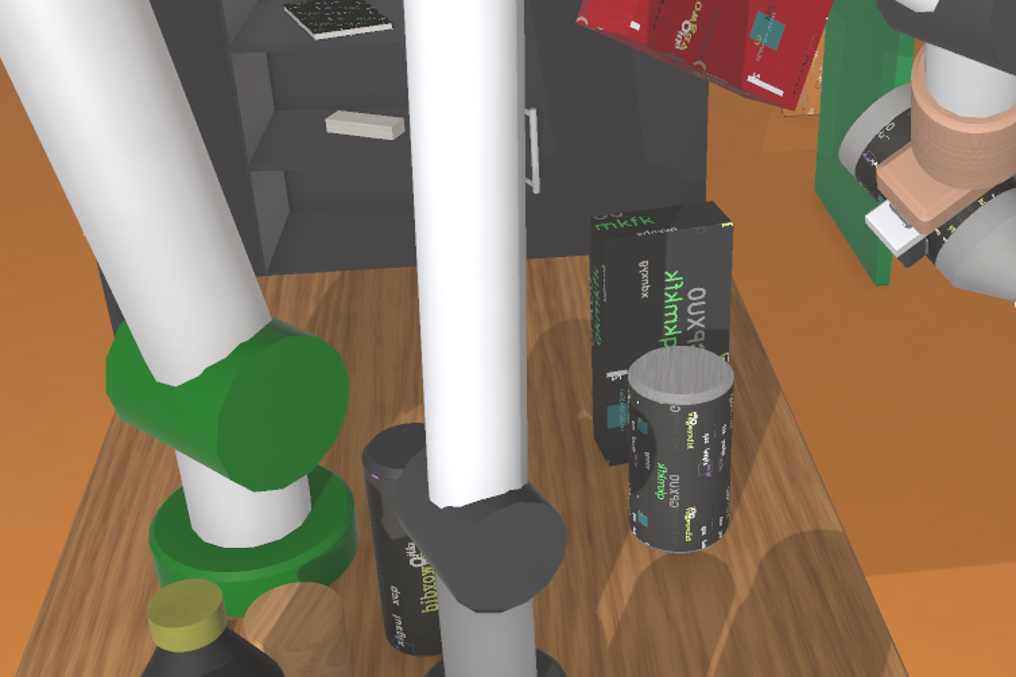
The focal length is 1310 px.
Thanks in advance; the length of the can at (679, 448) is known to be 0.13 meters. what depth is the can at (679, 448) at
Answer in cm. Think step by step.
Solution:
Actual size = 13.0 cm (your figure)
Opposite edges: (681, 346), (681, 552)
Size in pixels = 552 - 346 = 206 px
Depth = focal length * actual size / size in pixels = 1310 * 13.0 / 206 = 82.7 cm
